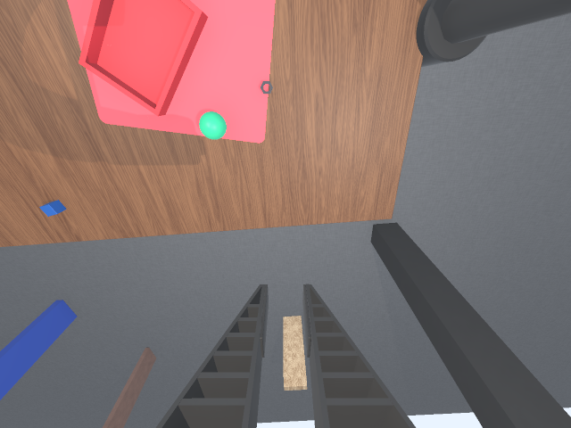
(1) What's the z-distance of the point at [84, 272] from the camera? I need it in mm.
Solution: about 1755mm
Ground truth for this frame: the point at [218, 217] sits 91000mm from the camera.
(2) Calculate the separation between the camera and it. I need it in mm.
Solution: Roughly 430mm. The 91000mm figure must have the wrong number or unit.
